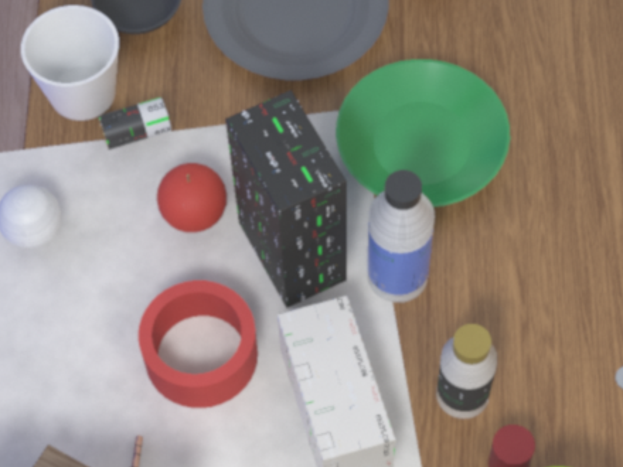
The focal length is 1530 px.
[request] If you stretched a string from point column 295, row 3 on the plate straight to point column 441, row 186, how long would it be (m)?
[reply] 0.25
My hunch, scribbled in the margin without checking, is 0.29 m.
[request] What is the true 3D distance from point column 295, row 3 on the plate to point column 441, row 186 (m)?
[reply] 0.25
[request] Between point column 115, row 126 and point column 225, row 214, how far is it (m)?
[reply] 0.13
